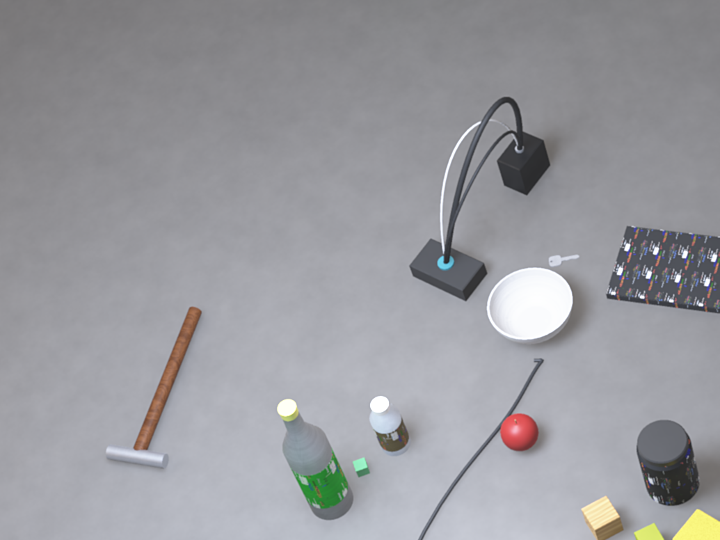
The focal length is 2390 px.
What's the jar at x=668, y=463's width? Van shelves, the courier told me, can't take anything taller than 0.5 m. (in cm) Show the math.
Depth ~ 380.8 cm
Opposite edges: (641, 468), (694, 456)
Apparent size = sqrt((694 - 641)**2 + (468 - 456)**2) = 54 px
Physical size = depth * apparent size / focal length = 380.8 * 54 / 2390 = 8.6 cm
